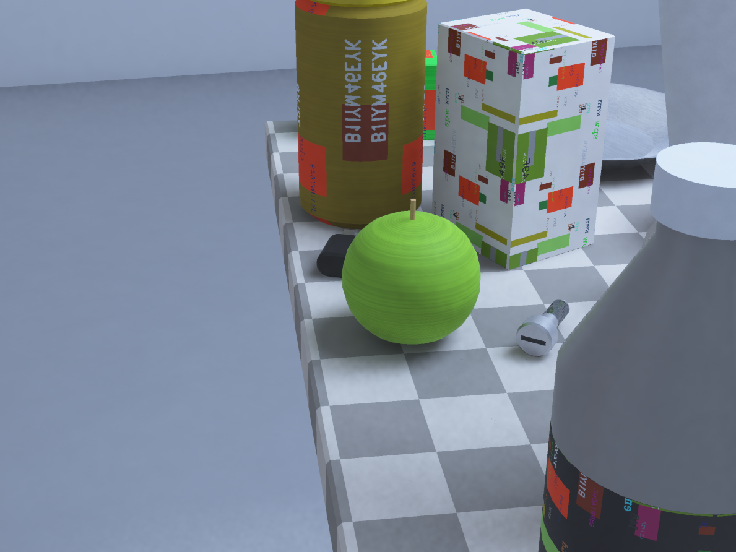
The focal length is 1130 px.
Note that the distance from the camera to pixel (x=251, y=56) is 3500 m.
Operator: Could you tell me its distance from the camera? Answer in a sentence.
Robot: That 3500 m doesn't fit this picture. I'd estimate 3455mm.
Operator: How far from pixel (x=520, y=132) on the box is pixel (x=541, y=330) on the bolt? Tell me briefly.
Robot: Looks like 119mm.
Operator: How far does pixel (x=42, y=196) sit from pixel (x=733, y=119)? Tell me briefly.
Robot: roughly 2375mm
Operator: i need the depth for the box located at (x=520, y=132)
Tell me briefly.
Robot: Close to 609mm.
